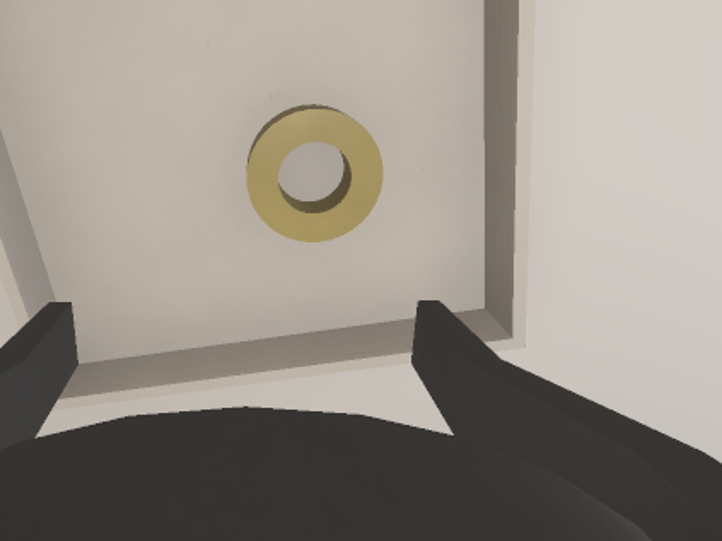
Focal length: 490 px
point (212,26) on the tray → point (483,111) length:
127 mm
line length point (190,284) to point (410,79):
143 mm
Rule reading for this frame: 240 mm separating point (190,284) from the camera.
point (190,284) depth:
240 mm
